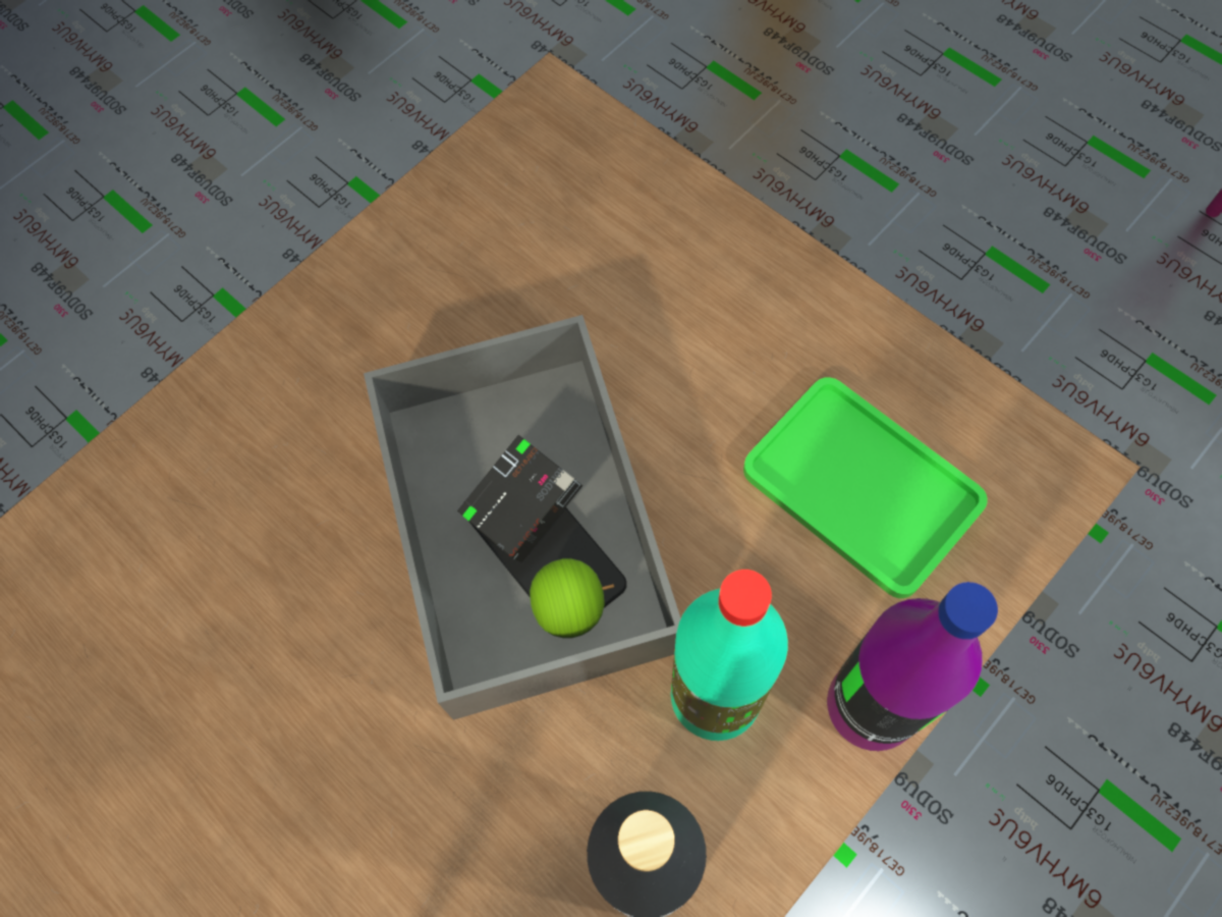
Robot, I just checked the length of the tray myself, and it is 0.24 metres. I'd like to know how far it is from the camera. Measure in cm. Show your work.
Physical size = 24.0 cm (from the question)
Endpoints: (782, 418), (948, 551)
Size in pixels = √((948 − 782)² + (551 − 418)²) = 213 px
Focal length ≈ 1100 px
Depth = focal length × physical size ÷ size in pixels = 1100 × 24.0 ÷ 213 = 123.9 cm
